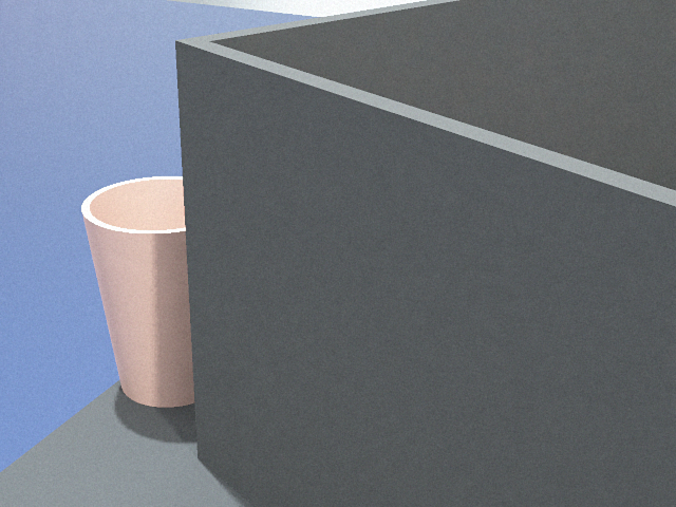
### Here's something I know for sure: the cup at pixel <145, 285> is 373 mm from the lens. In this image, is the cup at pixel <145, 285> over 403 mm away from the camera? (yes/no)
no

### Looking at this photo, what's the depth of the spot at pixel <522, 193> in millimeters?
218 mm

